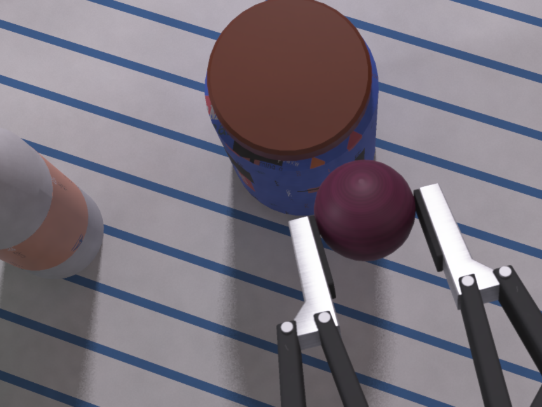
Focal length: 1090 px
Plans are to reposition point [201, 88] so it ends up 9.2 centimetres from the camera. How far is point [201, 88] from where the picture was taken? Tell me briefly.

Roughly 68.6 centimetres from the viewpoint.

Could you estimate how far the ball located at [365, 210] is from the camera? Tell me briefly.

43.8 centimetres from the camera.

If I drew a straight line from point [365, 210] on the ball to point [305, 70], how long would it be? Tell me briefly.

11.7 centimetres

